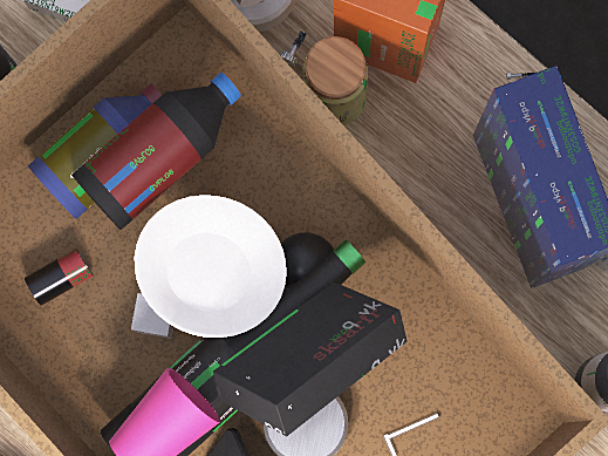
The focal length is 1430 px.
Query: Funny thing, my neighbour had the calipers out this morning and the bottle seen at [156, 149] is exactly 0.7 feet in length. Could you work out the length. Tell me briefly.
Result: Using the given value, 0.7 feet.
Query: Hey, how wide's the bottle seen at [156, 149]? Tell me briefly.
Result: 0.3 feet
